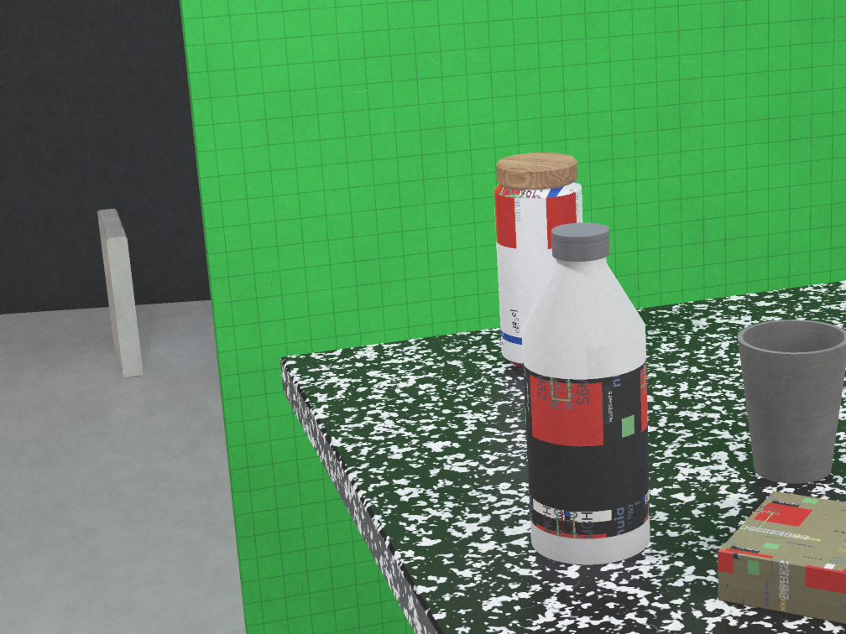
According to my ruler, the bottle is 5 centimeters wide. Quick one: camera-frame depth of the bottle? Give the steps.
Real size ≈ 5.0 cm (given)
Opposite edges: (524, 395), (647, 391)
Size in the image = √((647 − 524)² + (395 − 391)²) = 123 px
Focal length ≈ 1680 px
Distance from the camera = focal length × real size ÷ size in the image = 1680 × 5.0 ÷ 123 = 68.3 cm
